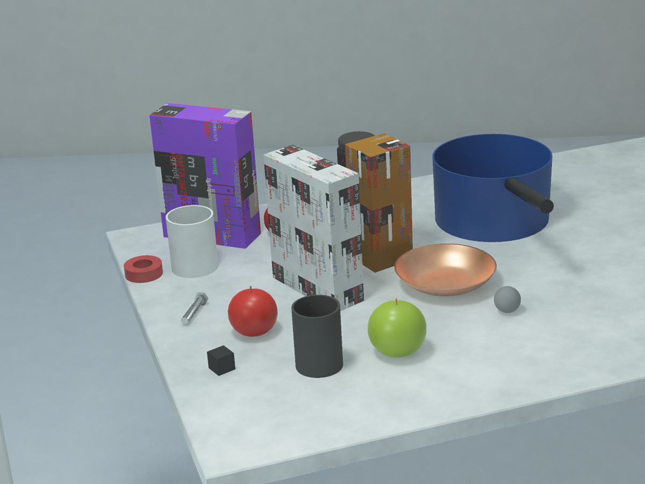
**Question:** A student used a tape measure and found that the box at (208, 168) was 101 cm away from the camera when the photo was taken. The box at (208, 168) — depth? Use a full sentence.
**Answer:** The box at (208, 168) has a depth from the camera of 101 cm.

